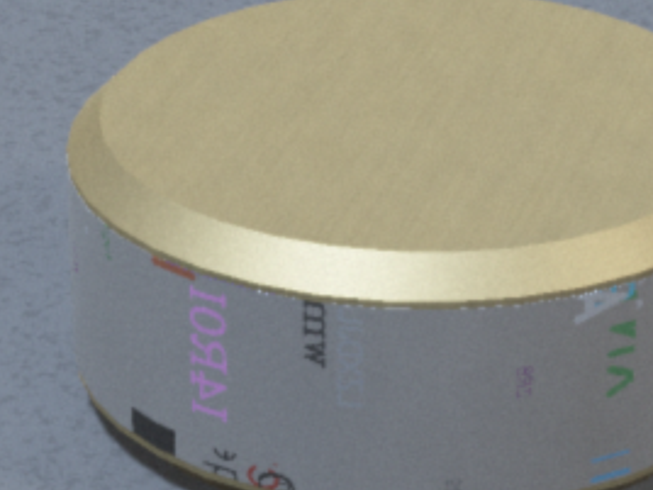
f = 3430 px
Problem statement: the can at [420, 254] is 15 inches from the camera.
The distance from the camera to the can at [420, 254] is 15 inches.
